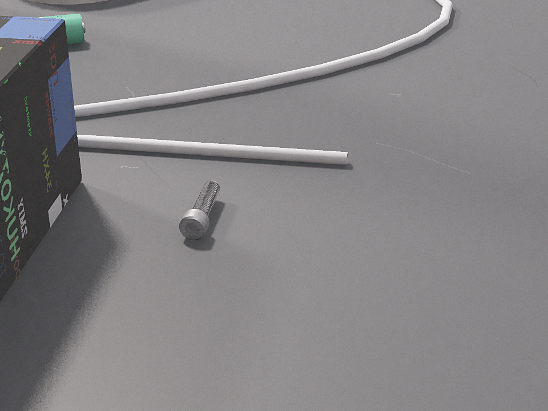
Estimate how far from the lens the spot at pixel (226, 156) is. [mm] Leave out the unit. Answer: 410
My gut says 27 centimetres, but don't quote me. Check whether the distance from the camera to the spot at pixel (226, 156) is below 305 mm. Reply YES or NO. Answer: NO.
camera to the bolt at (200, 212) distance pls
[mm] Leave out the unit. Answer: 356
